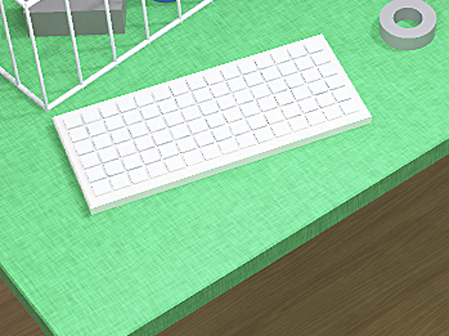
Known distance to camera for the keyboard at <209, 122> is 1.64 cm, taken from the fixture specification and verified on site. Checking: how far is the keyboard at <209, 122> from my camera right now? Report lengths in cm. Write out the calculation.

1.64 cm can't be right, so I'll go by the picture.
Actual span ≈ 30.0 cm
Opposite edges: (71, 166), (346, 76)
Span in the image = sqrt((346 - 71)^2 + (166 - 76)^2) = 289 px
Focal length ≈ 1600 px
Distance from the camera = focal length * actual span / span in the image = 1600 * 30.0 / 289 = 166.1 cm
